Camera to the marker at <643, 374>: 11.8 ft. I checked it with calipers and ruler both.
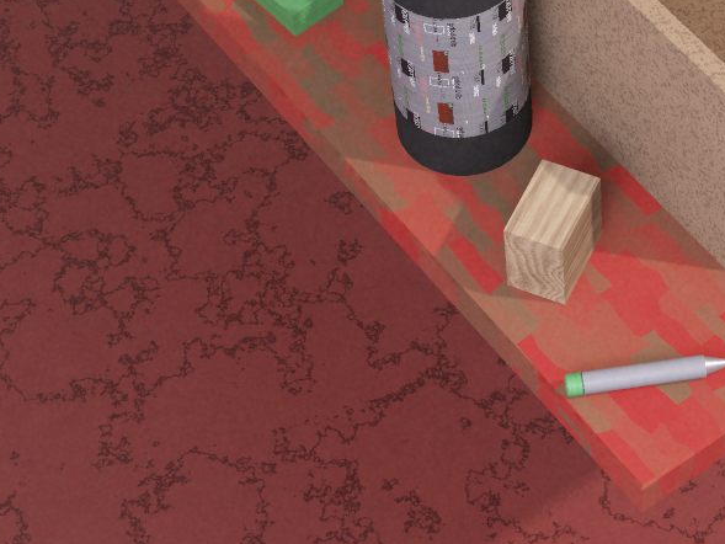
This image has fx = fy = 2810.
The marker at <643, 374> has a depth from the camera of 11.8 ft.
